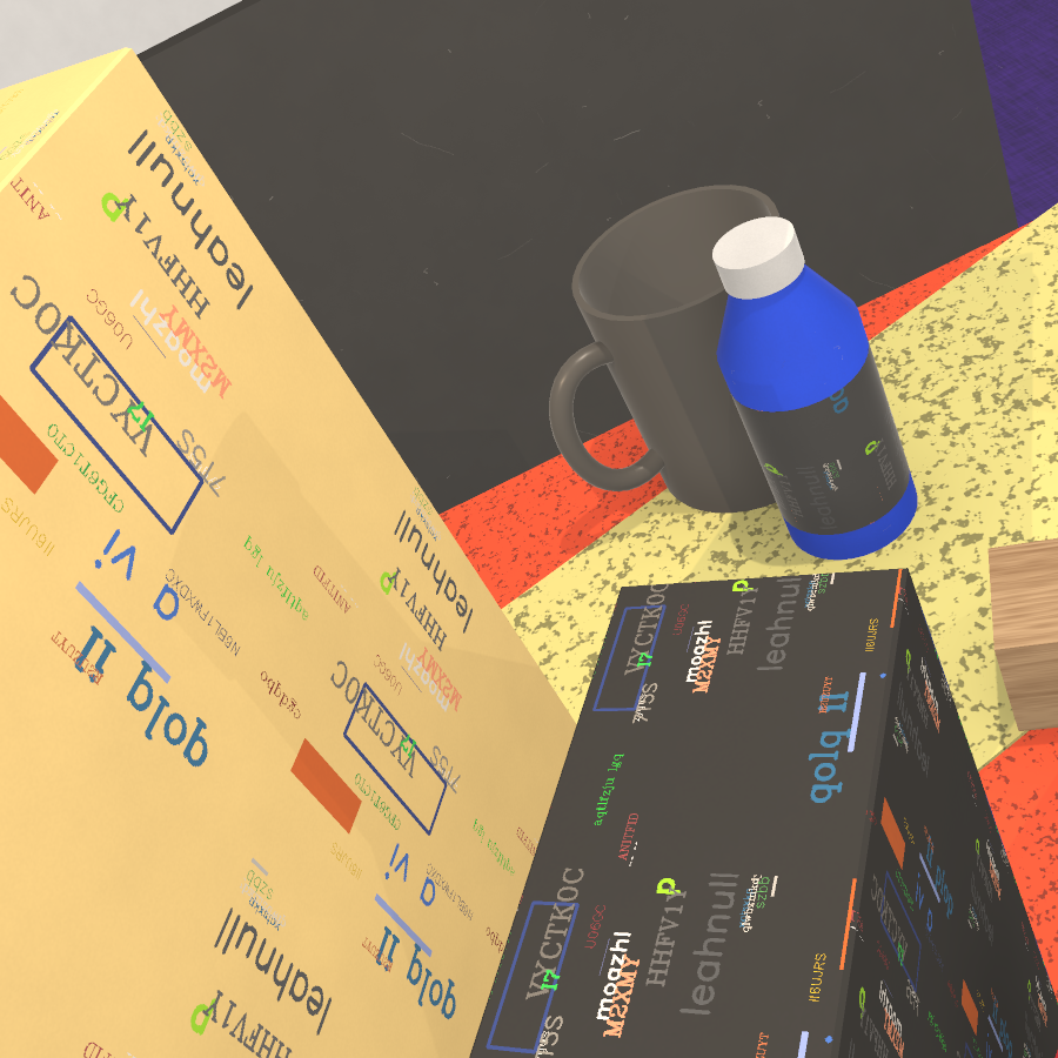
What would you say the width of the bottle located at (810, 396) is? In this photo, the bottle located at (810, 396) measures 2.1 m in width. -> I think there's been a mix-up: it looks like 2.1 inches, not 2.1 m.
